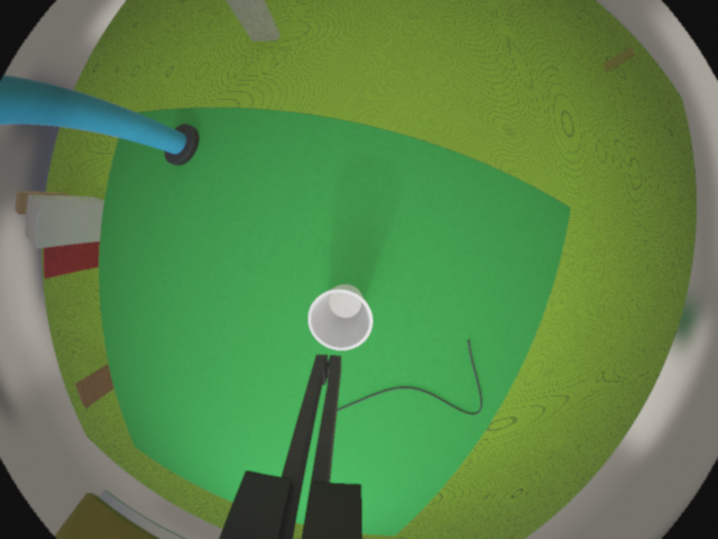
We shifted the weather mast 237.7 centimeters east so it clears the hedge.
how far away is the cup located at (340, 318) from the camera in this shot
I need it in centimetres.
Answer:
42.9 centimeters
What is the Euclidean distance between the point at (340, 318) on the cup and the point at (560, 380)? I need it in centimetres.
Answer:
210.7 centimeters
